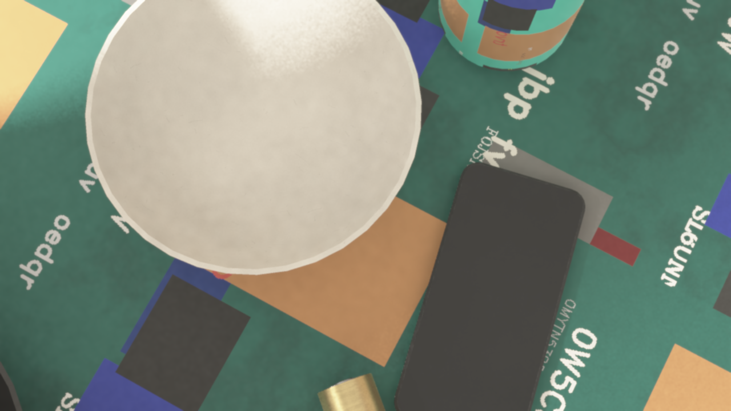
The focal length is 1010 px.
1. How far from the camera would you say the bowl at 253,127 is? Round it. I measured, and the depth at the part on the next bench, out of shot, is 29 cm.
62 cm
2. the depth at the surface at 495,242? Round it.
60 cm
